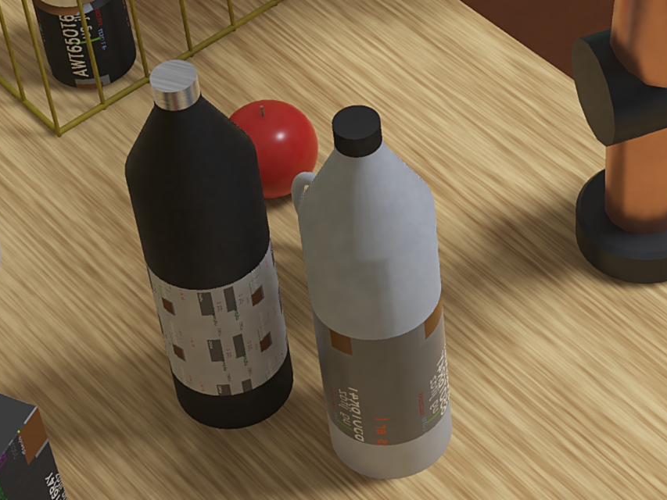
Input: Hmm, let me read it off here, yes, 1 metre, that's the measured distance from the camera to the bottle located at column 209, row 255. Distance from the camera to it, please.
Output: 1 metre
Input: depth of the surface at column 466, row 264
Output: 1.17 metres
